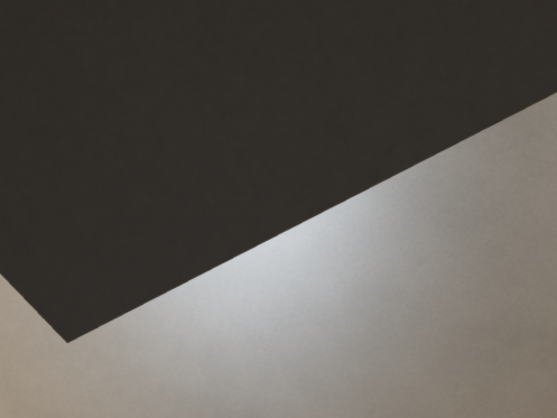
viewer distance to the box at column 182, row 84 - 15.3cm
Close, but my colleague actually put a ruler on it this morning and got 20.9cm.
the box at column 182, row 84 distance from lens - 20.9cm
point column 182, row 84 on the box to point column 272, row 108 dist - 2cm
